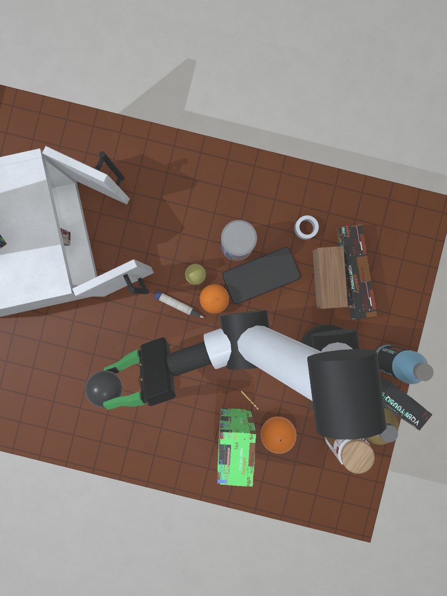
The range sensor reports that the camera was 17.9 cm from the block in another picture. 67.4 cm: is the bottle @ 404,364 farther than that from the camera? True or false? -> true
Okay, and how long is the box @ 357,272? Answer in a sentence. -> My estimate is 18.7 cm.
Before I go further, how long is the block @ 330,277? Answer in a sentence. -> I'd say 11.8 cm.
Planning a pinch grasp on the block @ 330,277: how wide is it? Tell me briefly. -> About 6.1 cm.
